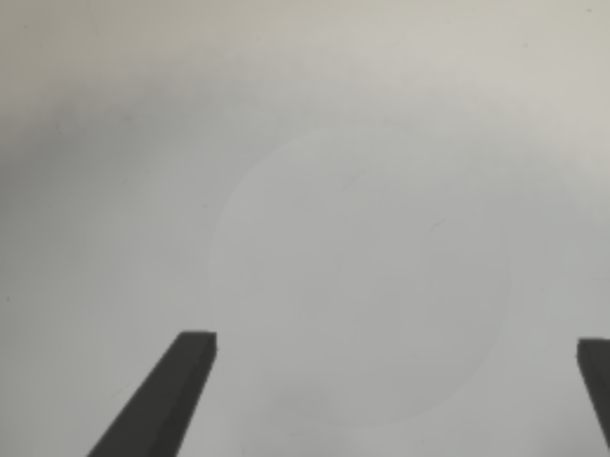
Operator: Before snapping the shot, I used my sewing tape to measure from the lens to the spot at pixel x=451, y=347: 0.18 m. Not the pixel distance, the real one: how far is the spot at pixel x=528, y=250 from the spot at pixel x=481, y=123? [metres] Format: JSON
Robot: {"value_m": 0.03}
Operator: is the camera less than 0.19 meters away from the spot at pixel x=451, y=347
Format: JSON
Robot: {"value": true}
